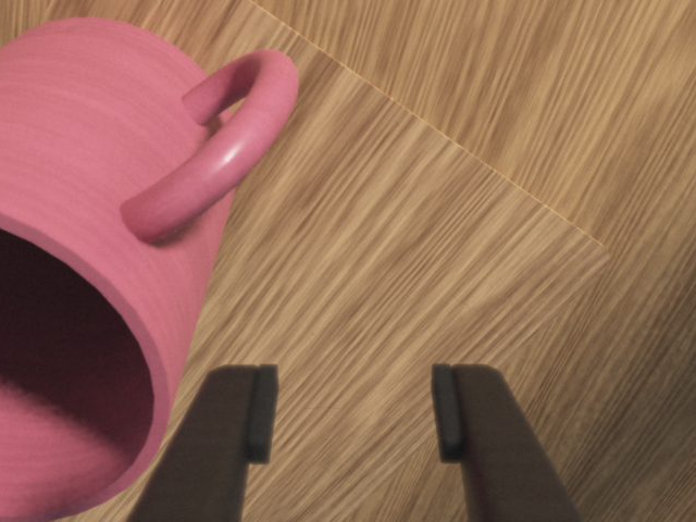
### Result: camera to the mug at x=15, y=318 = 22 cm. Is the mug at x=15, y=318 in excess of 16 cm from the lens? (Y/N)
Y.

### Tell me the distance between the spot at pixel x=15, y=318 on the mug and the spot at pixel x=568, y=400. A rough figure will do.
I get 21 cm.

